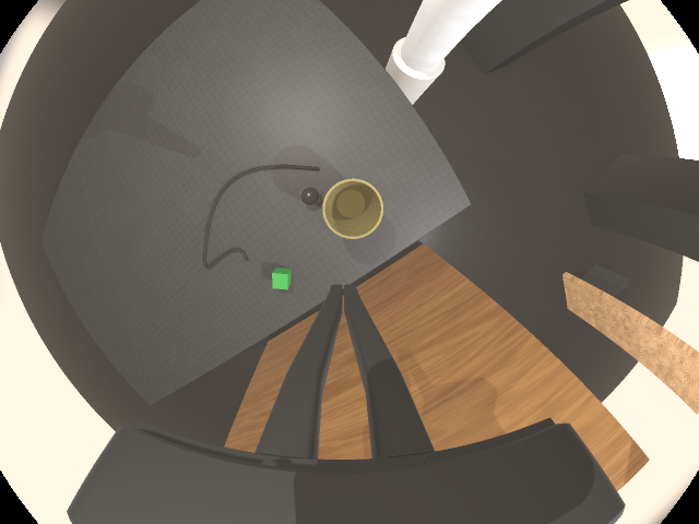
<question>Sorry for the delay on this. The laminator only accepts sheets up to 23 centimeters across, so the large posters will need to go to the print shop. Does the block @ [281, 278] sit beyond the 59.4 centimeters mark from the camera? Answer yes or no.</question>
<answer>no</answer>
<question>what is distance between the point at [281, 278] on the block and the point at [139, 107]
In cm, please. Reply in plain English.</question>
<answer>I get 47.3 centimeters.</answer>
